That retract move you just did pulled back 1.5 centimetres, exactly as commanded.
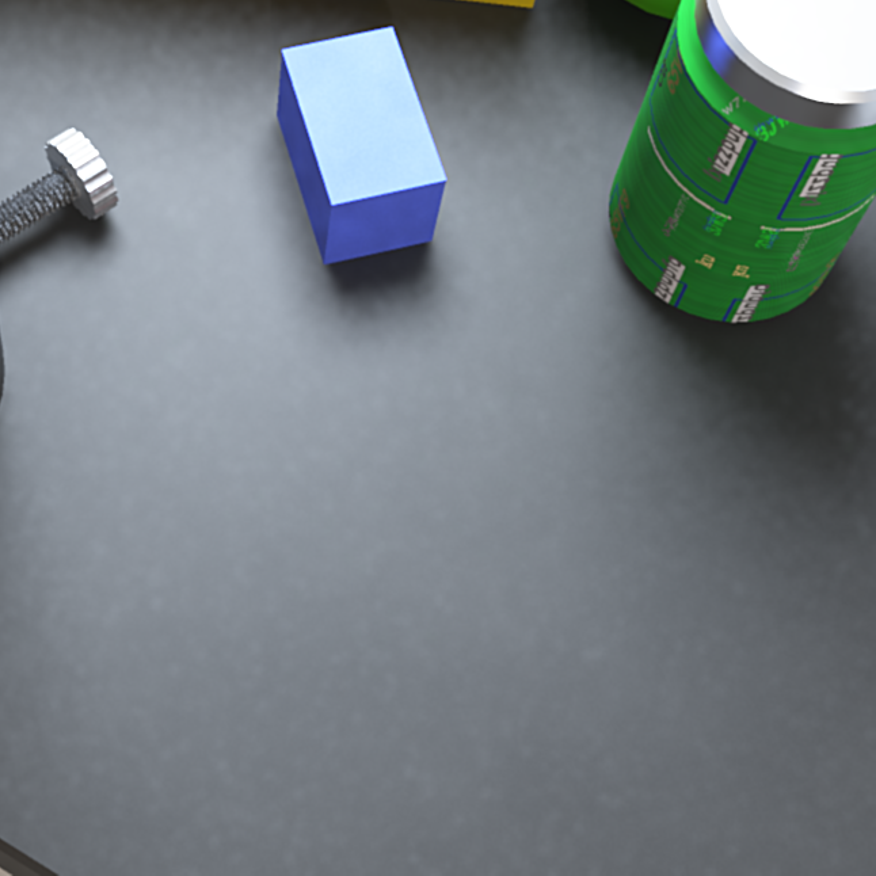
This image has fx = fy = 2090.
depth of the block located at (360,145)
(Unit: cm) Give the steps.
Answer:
Physical size: about 5.7 cm
Edge pixels: (327, 41), (393, 248)
Size in the image = sqrt((393 - 327)^2 + (248 - 41)^2) = 217 px
Depth = focal length * physical size / size in the image = 2090 * 5.7 / 217 = 54.9 cm
